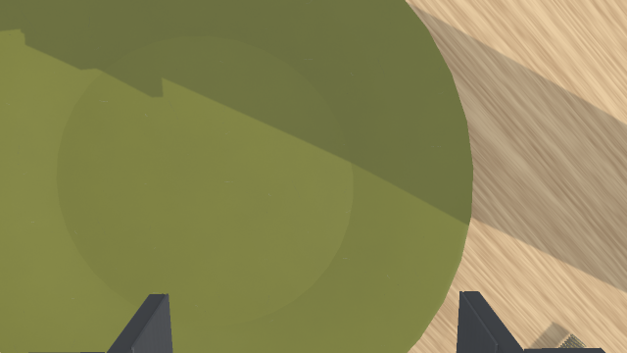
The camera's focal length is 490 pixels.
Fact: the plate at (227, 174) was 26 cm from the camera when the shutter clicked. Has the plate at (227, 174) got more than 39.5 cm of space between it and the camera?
nope

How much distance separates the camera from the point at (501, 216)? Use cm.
26.9 cm

